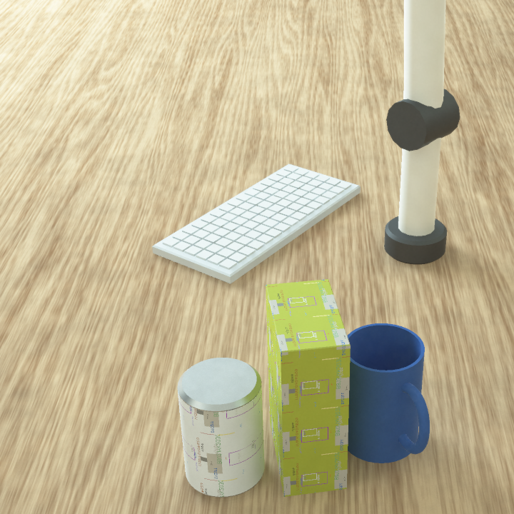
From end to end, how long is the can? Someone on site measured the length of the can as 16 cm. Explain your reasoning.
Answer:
True size ≈ 16.0 cm (given)
There's nothing to calculate: the length is 16.0 cm.
